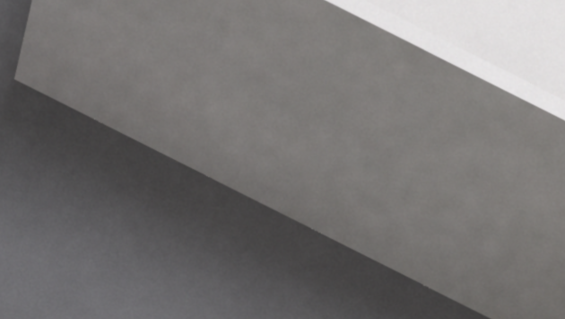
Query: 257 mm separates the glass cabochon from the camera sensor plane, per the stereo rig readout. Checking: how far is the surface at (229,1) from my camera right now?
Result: 574 mm
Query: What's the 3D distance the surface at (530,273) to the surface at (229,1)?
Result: 138 mm
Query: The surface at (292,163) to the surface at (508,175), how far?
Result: 78 mm
